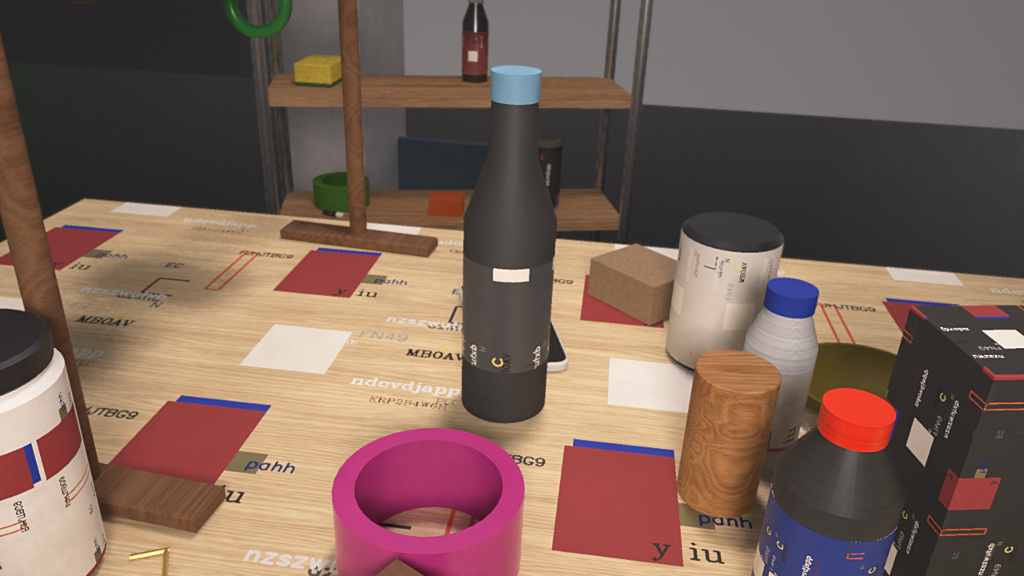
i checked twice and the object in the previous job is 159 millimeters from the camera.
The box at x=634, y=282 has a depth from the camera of 680 millimeters.
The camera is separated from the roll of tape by 457 millimeters.
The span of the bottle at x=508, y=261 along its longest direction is 234 millimeters.
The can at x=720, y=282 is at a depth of 573 millimeters.
